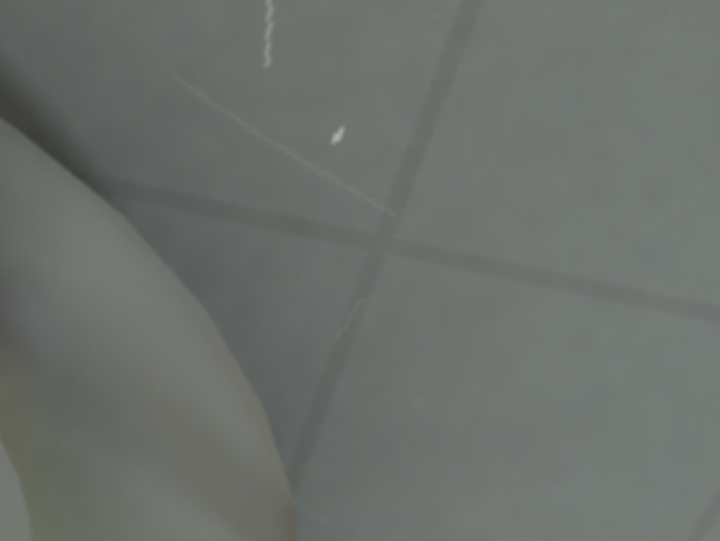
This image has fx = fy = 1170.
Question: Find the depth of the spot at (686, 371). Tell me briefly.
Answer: Depth: 15.8 centimetres.

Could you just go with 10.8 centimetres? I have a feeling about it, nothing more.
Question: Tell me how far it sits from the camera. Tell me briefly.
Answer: Estimated at 15.8 centimetres.

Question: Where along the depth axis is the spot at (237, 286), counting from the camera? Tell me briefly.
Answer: About 14.3 centimetres.

